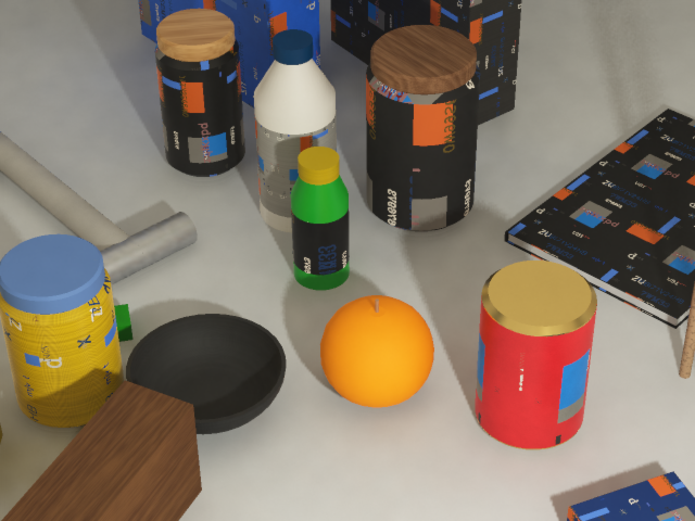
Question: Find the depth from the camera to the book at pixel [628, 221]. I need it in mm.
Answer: Around 1211 millimetres.

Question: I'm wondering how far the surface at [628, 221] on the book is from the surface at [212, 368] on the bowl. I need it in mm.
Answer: Around 353 millimetres.

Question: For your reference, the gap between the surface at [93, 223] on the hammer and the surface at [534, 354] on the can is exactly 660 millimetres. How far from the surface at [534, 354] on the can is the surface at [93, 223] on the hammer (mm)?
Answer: 660 millimetres.

